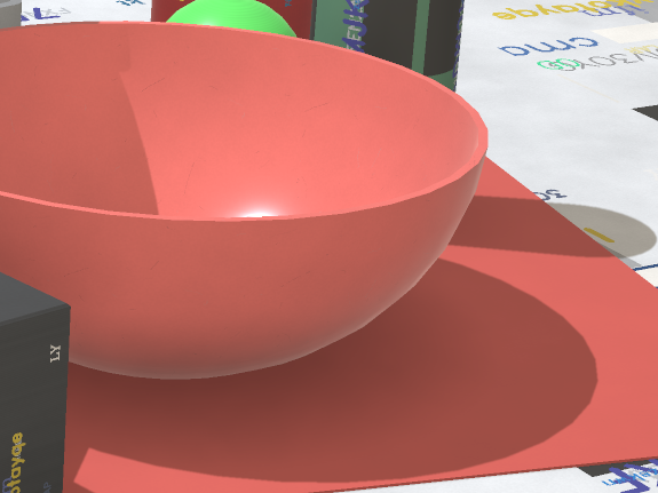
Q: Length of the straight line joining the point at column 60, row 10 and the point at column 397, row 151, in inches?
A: 13.4 inches
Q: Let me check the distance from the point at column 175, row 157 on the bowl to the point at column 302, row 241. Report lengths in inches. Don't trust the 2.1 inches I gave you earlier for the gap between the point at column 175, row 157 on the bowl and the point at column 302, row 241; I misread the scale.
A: 6.9 inches
